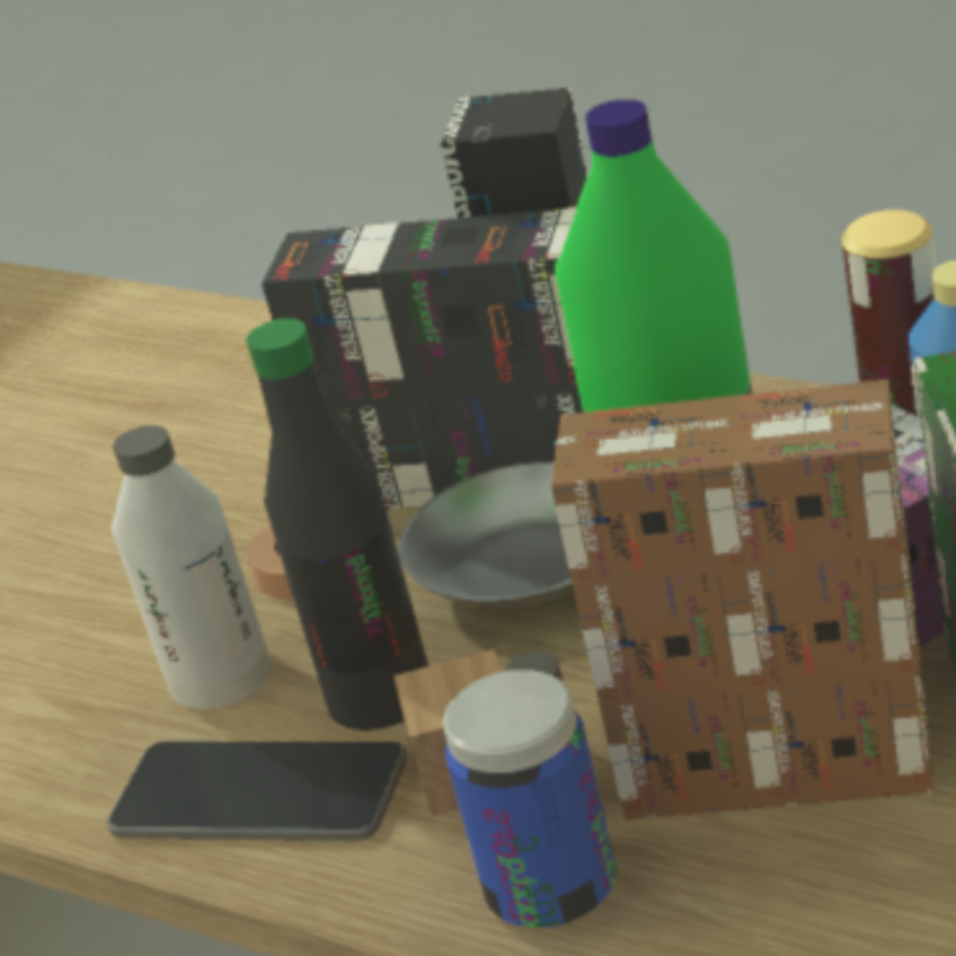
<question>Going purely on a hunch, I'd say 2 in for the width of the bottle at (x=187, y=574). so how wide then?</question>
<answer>about 2.3 in</answer>
